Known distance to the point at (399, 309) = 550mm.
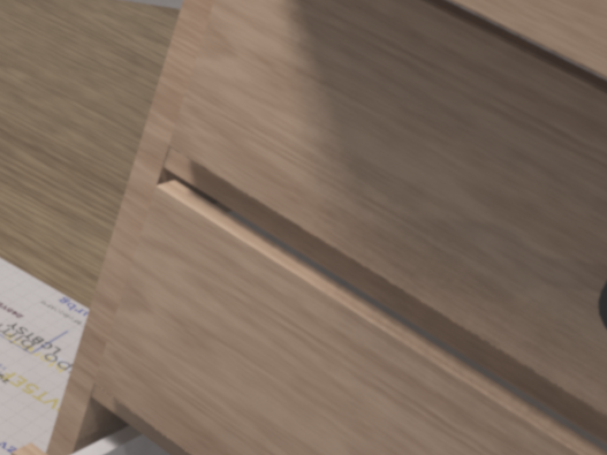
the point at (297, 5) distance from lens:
532mm
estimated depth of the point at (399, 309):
550mm
